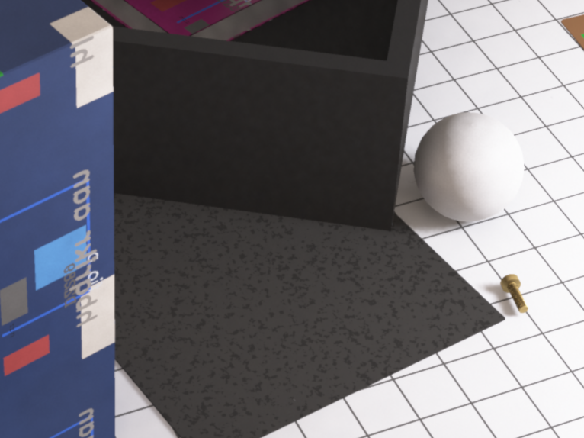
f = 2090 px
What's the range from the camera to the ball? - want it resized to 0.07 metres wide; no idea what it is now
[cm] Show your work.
True span ≈ 6.5 cm
Edge pixels: (414, 167), (523, 167)
Span in pixels = 523 - 414 = 109 px
Distance = focal length × true span / span in pixels = 2090 × 6.5 / 109 = 124.6 cm
